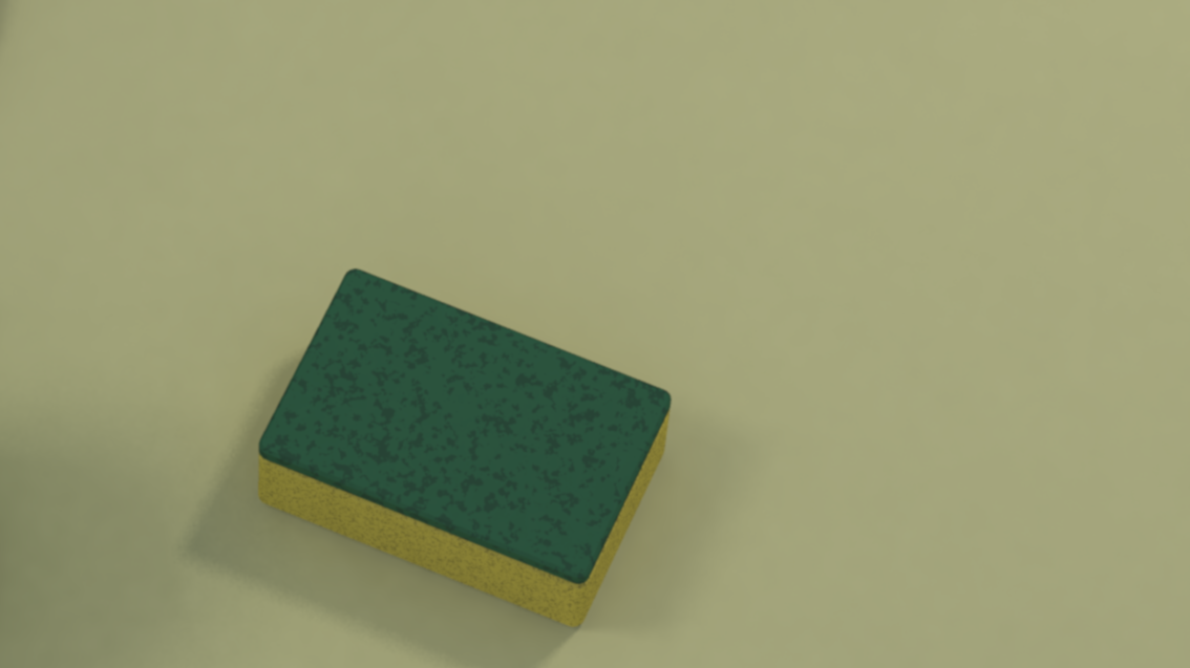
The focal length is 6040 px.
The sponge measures 8 centimetres across.
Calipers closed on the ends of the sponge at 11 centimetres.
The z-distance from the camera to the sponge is 180 centimetres.
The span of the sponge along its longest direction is 11 centimetres.
